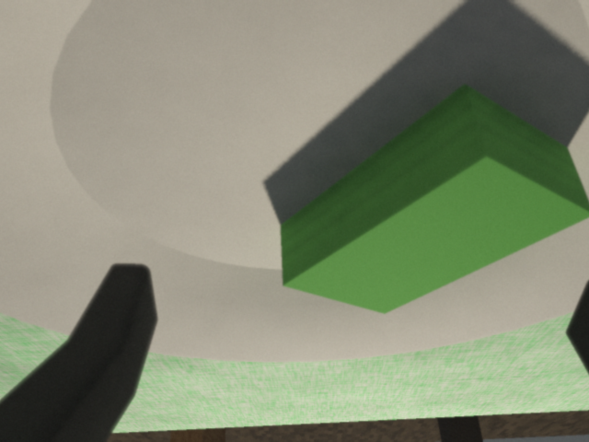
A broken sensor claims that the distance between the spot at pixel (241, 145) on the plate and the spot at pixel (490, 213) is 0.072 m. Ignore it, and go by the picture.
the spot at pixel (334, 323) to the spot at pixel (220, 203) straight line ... 0.079 m
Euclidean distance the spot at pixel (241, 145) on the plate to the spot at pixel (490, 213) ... 0.061 m
